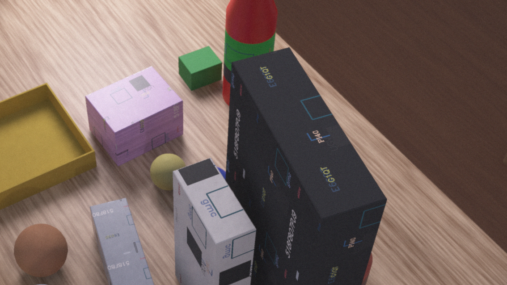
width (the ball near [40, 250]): 56 mm.
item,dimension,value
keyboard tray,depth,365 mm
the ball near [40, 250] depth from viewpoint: 888 mm.
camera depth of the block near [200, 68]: 1086 mm.
